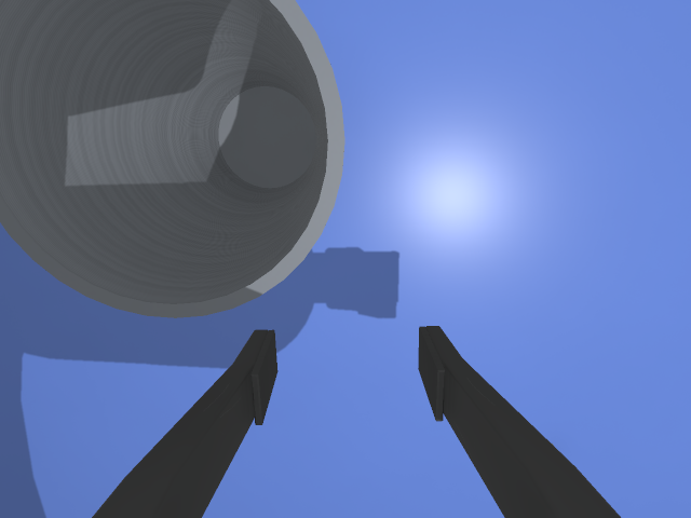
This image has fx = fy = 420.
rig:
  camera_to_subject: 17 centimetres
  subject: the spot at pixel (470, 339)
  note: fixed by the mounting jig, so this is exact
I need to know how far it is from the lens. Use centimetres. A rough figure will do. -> 17 centimetres
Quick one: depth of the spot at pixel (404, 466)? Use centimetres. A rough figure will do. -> 19 centimetres
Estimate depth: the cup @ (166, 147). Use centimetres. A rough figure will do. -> 11 centimetres
